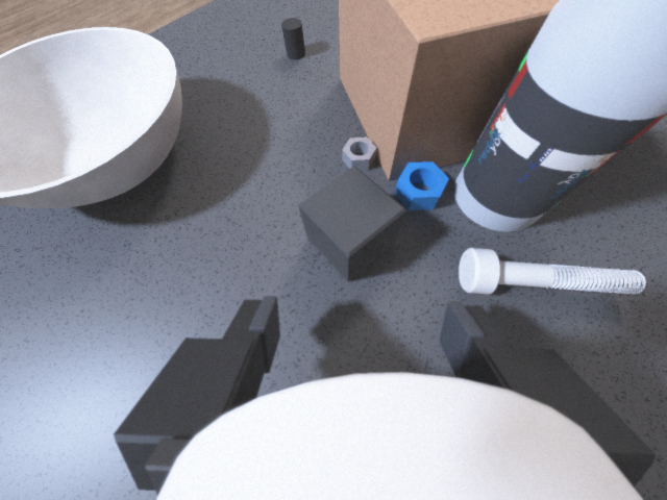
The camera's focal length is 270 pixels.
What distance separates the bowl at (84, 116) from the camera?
204 millimetres
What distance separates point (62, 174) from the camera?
187 millimetres
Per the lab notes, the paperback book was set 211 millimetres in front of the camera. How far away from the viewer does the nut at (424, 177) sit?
172 millimetres
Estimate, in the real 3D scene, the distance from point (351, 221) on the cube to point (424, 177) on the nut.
75 millimetres
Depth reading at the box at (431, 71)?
117 millimetres
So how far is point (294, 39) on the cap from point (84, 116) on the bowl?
169 millimetres
